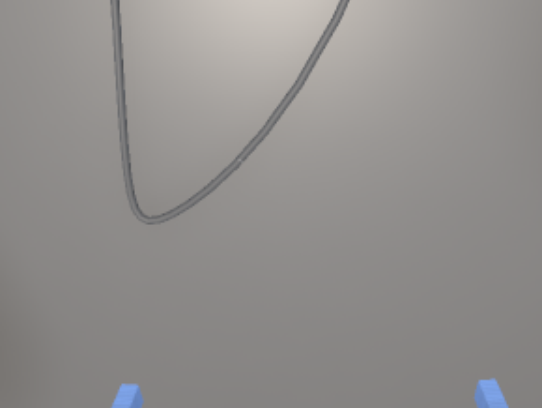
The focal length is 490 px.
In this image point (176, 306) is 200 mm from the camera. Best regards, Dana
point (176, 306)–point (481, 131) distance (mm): 141
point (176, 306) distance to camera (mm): 200
